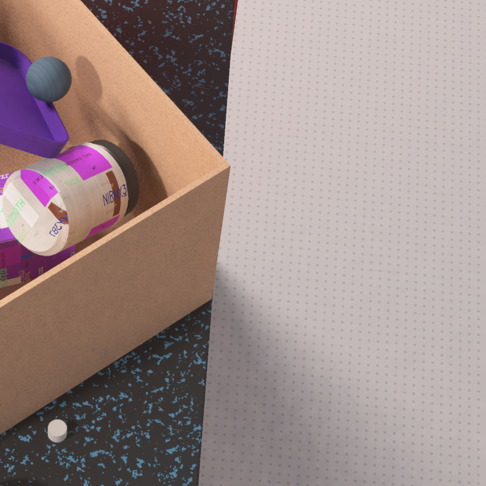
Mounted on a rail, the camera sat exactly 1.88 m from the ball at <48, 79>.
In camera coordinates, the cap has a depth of 1.9 m.
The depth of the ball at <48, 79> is 1.88 m.
